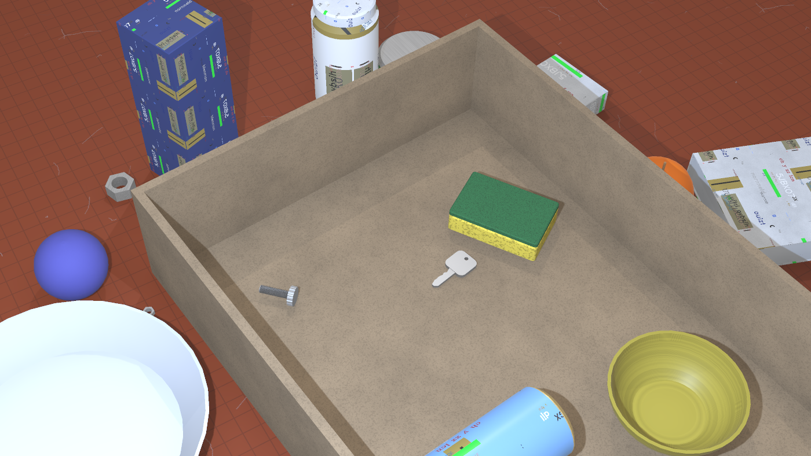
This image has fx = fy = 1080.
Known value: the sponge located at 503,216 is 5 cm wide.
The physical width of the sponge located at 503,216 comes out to 5 cm.
